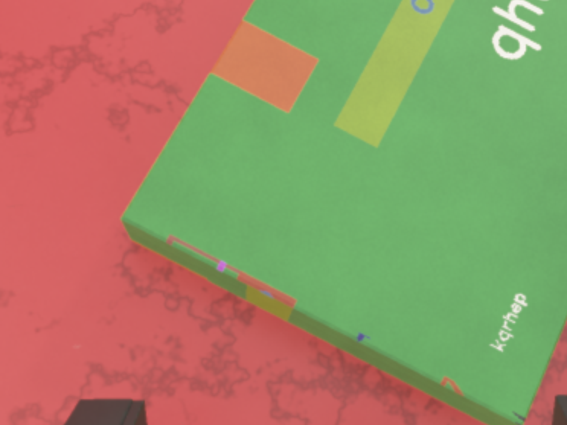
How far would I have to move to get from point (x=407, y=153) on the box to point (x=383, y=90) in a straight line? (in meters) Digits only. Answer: 0.018
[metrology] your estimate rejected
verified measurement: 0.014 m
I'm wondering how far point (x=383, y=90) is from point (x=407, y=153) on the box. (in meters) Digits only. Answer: 0.014
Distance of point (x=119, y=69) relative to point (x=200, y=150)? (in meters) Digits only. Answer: 0.036
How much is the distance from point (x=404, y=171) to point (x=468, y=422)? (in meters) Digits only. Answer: 0.054
